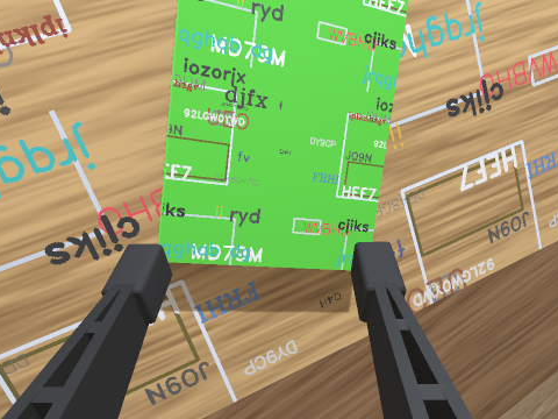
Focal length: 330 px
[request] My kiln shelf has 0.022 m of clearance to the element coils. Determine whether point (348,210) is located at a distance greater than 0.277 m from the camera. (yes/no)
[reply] No.
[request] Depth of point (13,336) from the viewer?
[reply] Around 0.177 m.
